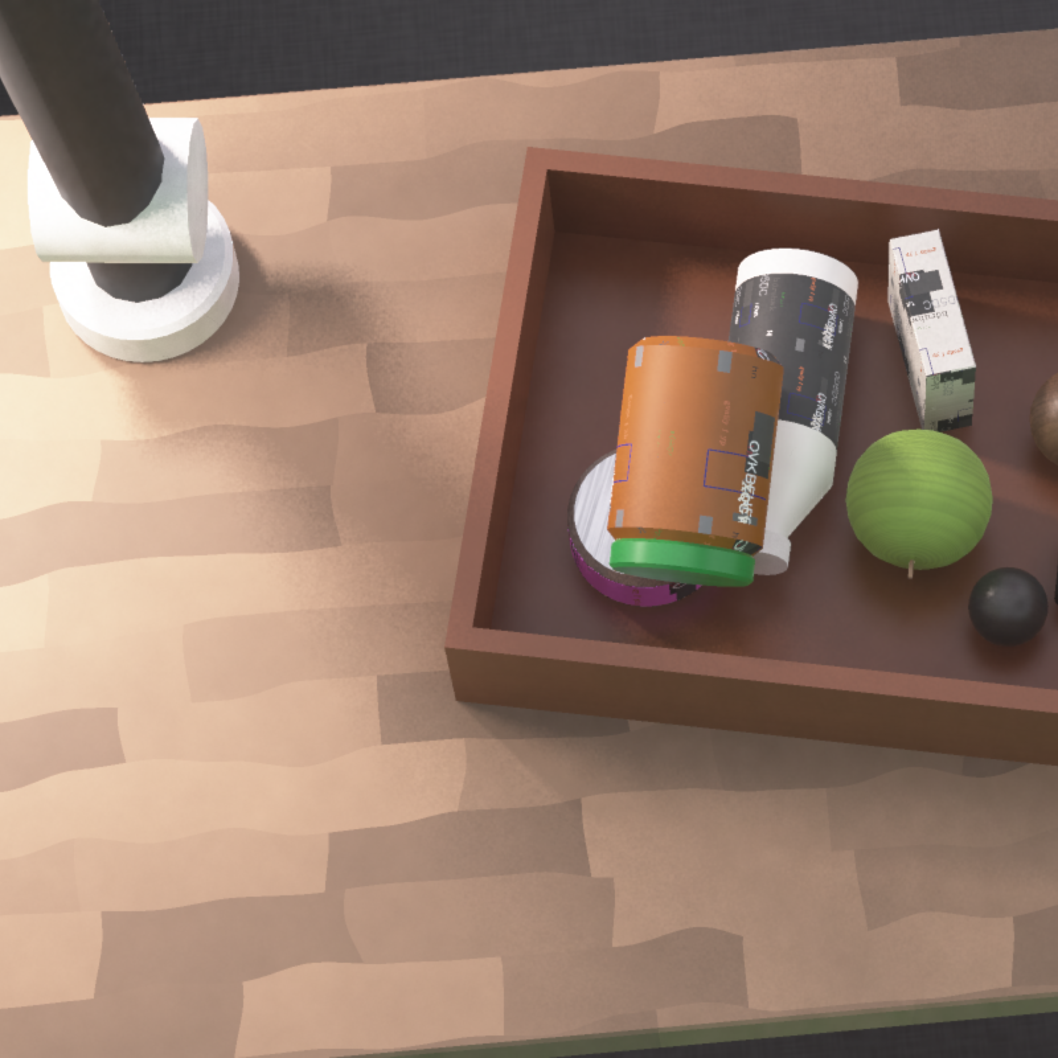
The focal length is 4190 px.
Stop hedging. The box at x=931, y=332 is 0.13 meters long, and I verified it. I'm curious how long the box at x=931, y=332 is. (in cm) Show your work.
True size = 13.0 cm, as given
Answer: 13.0 cm
